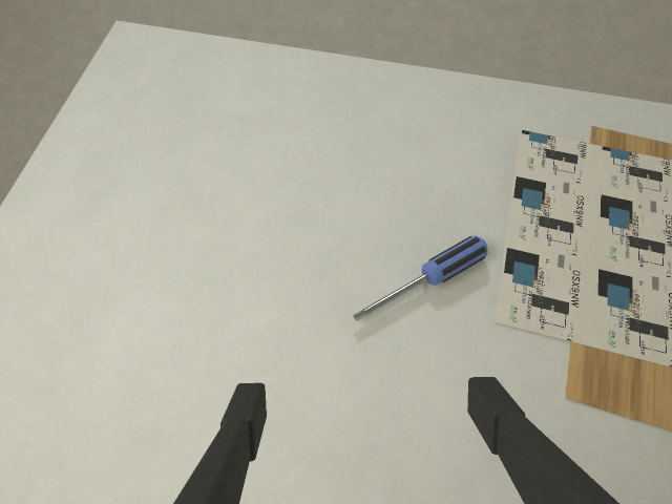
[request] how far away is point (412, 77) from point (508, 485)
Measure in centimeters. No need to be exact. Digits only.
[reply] 40
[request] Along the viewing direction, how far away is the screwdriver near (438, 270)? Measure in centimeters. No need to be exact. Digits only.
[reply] 37
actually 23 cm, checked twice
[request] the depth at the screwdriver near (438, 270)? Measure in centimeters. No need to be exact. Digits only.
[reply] 23
